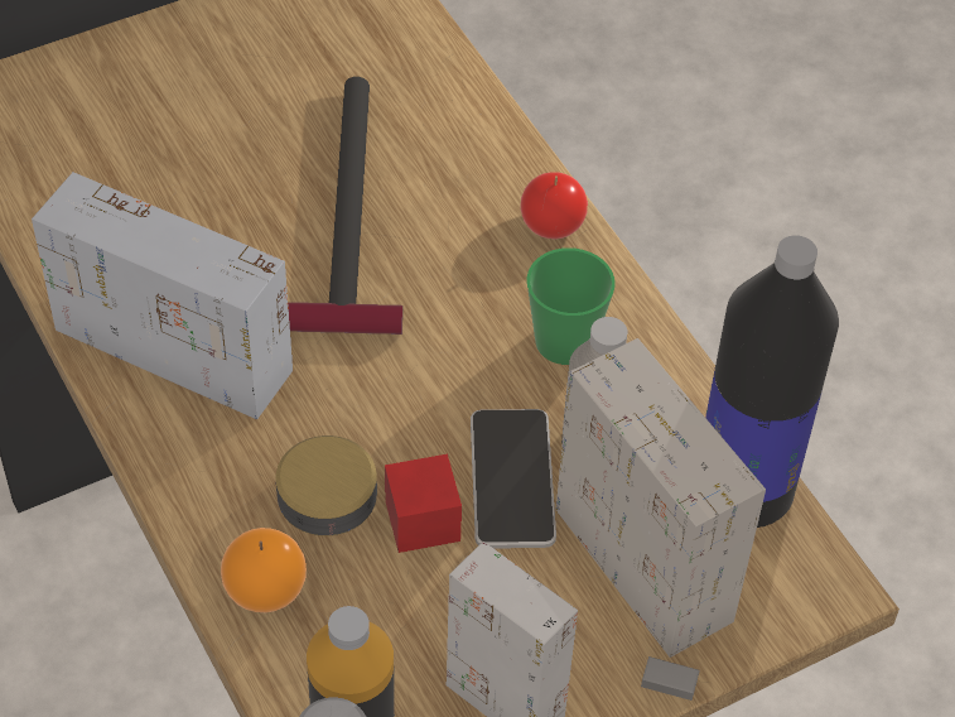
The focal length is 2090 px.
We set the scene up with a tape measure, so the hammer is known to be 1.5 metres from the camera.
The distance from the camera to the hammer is 1.5 metres.
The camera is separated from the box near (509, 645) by 1.2 metres.
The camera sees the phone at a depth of 1.4 metres.
